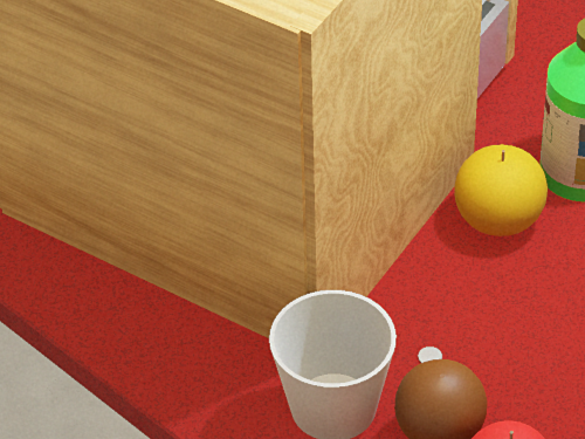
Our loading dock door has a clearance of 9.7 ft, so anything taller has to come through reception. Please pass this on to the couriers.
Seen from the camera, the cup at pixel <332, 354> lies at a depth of 5 ft.
